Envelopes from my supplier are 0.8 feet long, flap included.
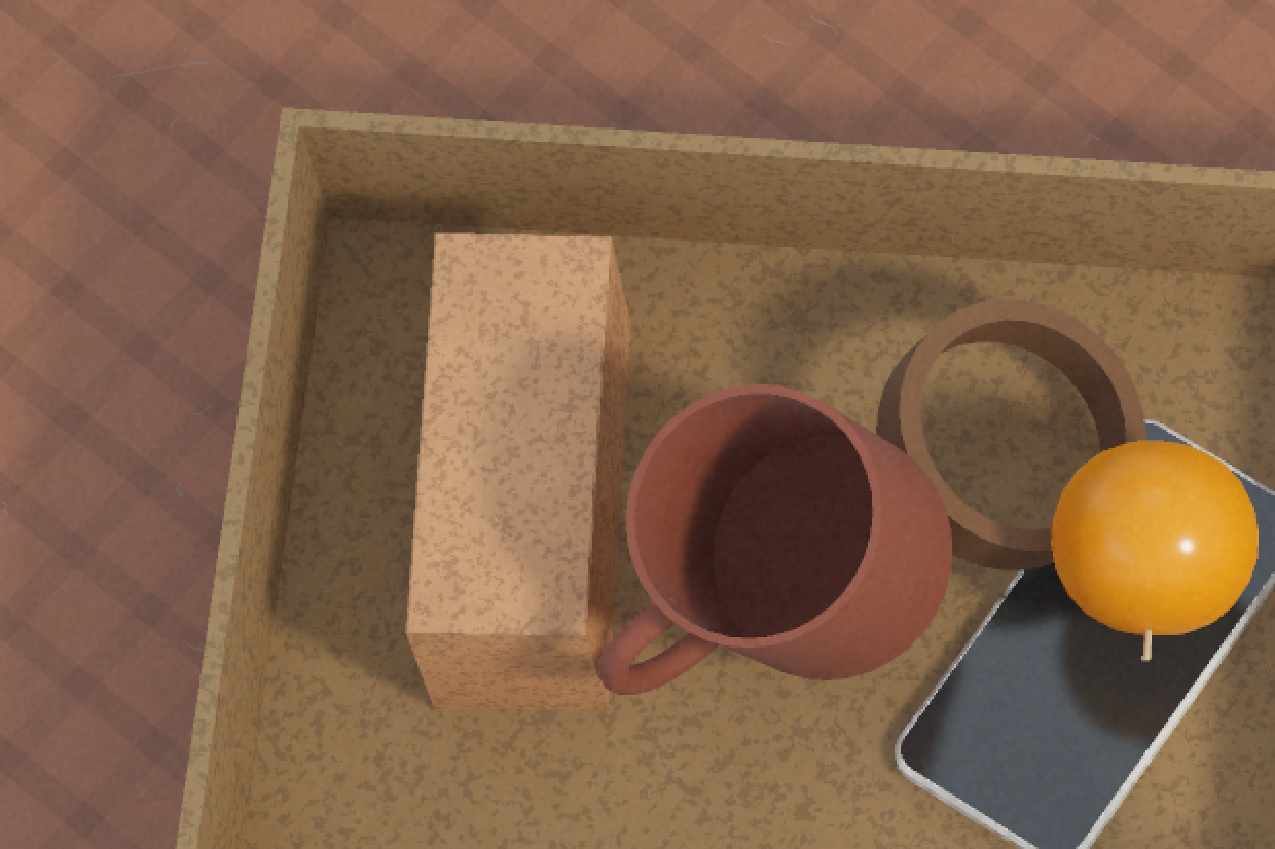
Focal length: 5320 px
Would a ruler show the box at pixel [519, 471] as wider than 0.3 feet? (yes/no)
No.
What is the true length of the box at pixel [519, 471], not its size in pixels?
About 0.5 feet.
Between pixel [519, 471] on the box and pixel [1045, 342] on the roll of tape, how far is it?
About 0.6 feet.
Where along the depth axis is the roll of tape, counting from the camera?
About 6.1 feet.
